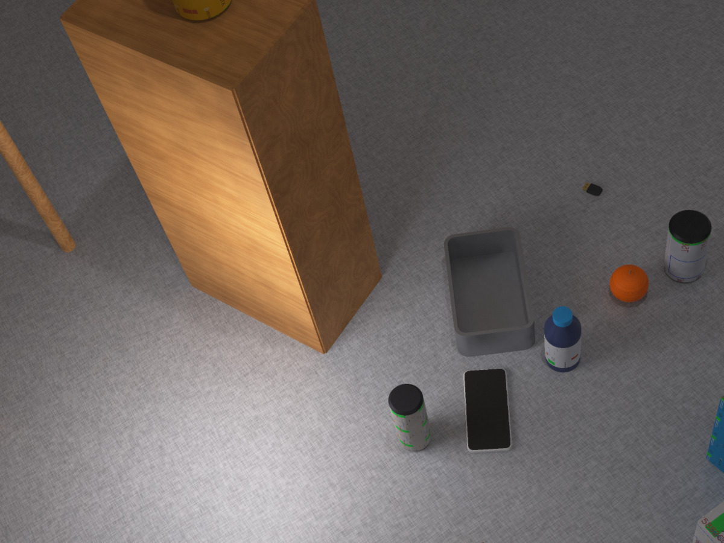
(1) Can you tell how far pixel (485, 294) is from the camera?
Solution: Pixel (485, 294) has a depth from the camera of 6.4 ft.
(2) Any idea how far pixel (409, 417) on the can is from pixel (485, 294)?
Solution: Taking depth into account, pixel (409, 417) on the can and pixel (485, 294) are 1.1 ft apart.
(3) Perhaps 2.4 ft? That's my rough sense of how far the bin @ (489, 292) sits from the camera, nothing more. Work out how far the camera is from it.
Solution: The camera depth at the bin @ (489, 292) is 6.4 ft.
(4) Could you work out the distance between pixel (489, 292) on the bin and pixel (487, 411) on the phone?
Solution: A straight line from pixel (489, 292) on the bin to pixel (487, 411) on the phone would be 0.7 ft long.
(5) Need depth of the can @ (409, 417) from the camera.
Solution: The z-distance from the camera to the can @ (409, 417) is 5.6 ft.
